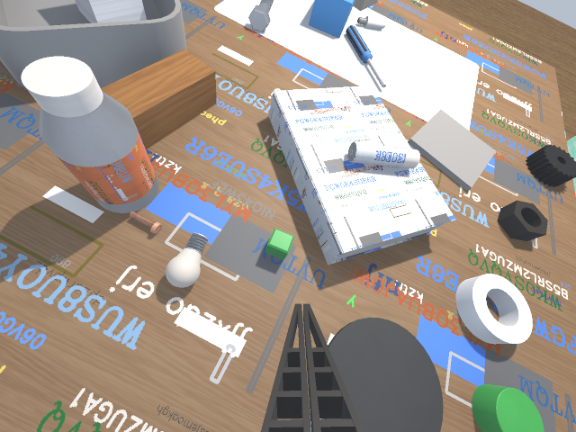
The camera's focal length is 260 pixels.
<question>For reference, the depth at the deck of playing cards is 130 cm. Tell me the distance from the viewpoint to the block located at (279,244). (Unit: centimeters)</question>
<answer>About 20.9 cm from the camera.</answer>
